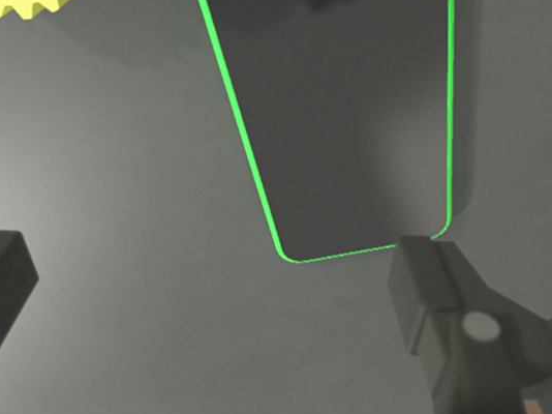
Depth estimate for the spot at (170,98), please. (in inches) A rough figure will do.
7 inches
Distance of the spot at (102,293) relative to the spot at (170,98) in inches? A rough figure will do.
4 inches
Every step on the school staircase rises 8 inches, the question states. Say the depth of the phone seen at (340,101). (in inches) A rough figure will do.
6 inches
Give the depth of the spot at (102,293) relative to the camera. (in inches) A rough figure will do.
9 inches
